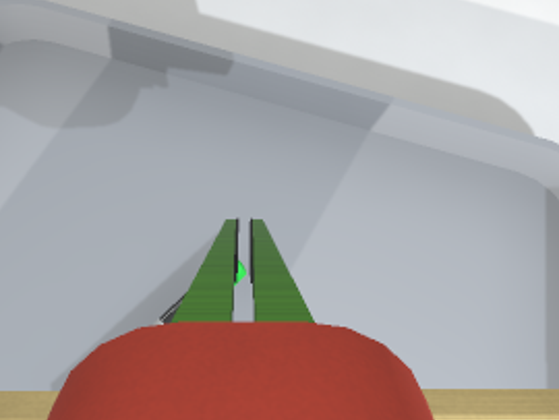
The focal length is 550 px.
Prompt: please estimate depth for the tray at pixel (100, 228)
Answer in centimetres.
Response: Approx. 21.7cm.

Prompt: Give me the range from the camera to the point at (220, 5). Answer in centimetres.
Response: Approx. 26.1cm.

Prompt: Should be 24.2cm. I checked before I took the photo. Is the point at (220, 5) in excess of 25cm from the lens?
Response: Nope.

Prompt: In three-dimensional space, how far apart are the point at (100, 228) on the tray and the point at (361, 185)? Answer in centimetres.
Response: Approx. 10cm.

